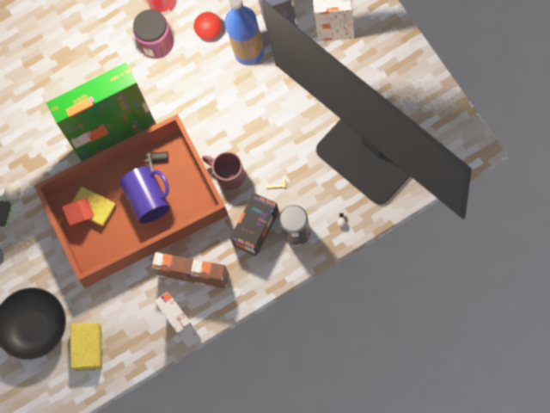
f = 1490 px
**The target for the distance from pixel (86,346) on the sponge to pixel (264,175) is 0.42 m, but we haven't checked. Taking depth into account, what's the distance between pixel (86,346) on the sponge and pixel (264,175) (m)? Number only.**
0.58

